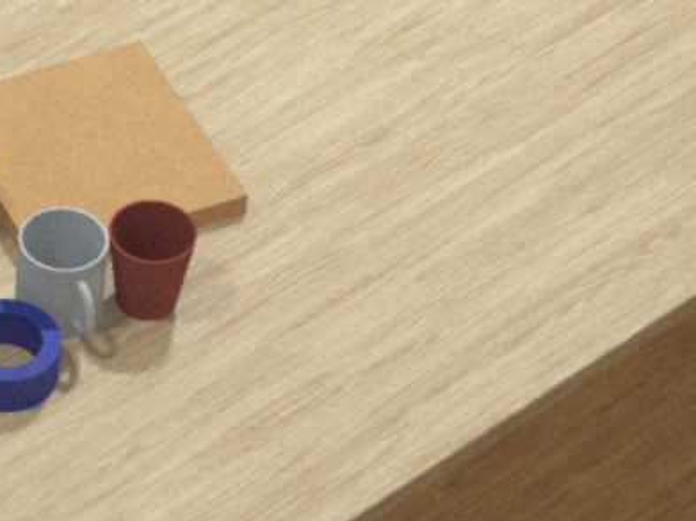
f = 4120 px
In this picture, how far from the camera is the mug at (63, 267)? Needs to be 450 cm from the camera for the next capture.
Roughly 429 cm from the viewpoint.

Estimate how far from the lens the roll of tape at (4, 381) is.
It's roughly 413 cm from the lens.

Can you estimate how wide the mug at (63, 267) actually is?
Looks like 9 cm.

